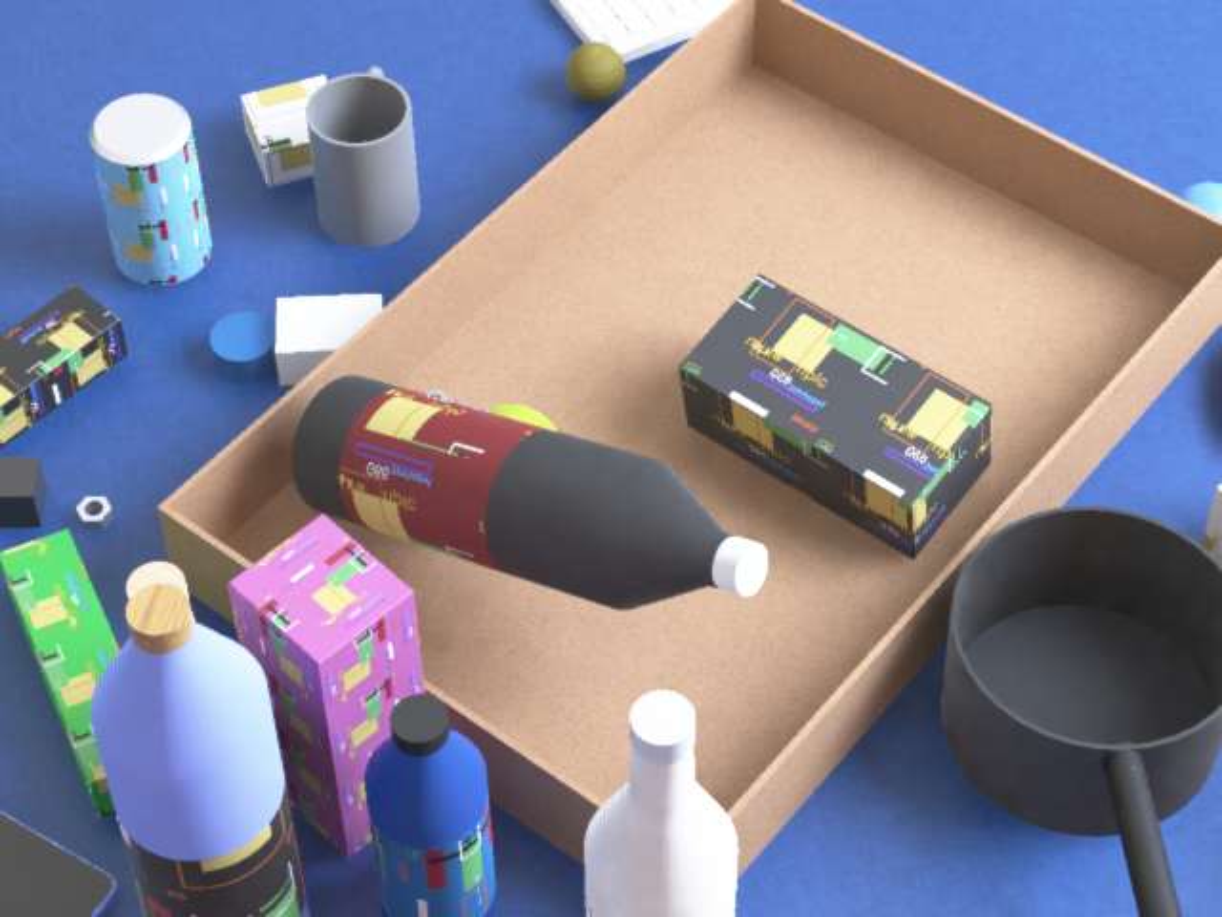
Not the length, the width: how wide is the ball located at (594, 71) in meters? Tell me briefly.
Maybe 0.04 m.
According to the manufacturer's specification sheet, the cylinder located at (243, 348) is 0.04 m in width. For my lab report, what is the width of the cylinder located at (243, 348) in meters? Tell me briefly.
0.04 m
